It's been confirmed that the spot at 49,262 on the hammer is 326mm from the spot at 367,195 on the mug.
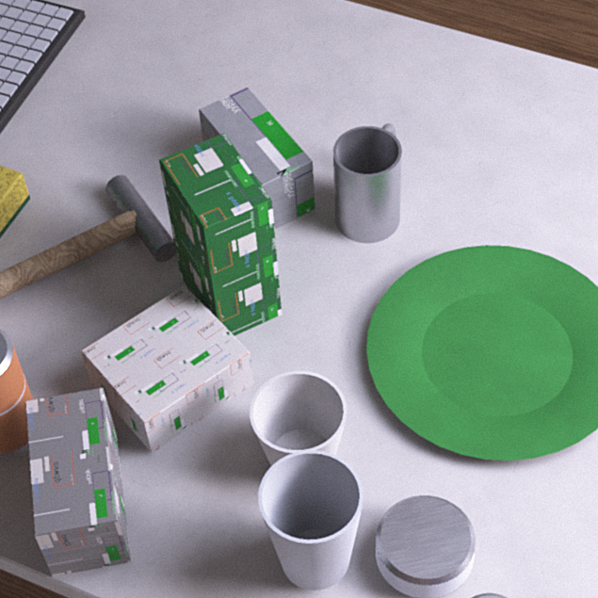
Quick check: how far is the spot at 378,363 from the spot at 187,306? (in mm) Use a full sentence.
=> In the real scene, the spot at 378,363 and the spot at 187,306 are separated by 188 mm, point to point.
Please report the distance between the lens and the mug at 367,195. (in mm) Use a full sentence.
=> The mug at 367,195 sits 1316 mm from the camera.
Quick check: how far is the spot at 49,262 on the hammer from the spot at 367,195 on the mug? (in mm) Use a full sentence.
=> A string stretched from the spot at 49,262 on the hammer to the spot at 367,195 on the mug would measure 326 mm.
